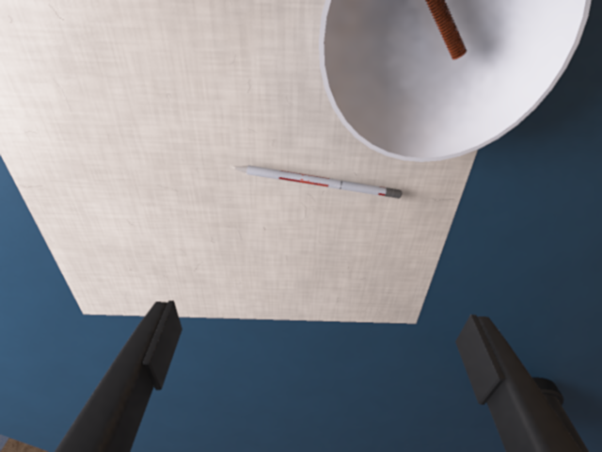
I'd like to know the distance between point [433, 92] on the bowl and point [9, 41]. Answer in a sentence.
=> The distance is about 0.301 metres.
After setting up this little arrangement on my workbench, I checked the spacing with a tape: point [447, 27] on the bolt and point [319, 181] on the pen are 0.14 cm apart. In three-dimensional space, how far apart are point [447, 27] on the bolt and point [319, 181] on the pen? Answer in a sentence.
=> Roughly 0.138 metres. The 0.14 cm figure must have the wrong number or unit.
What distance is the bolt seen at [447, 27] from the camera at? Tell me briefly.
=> Roughly 0.212 metres.
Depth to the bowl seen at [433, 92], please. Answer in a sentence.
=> The bowl seen at [433, 92] sits about 0.251 metres away.
